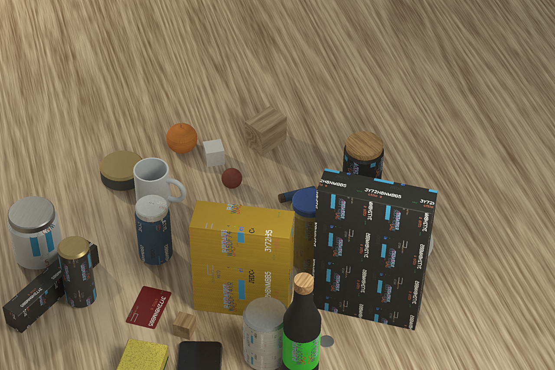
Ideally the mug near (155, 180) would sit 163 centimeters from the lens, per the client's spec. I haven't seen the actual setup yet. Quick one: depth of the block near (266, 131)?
224 centimeters
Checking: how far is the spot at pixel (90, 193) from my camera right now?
220 centimeters
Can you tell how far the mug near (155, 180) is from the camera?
211 centimeters
